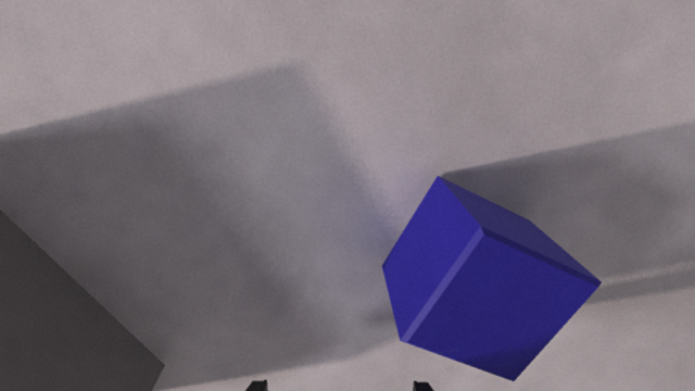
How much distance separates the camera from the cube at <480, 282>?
10.2 cm
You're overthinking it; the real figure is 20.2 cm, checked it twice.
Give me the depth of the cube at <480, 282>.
20.2 cm
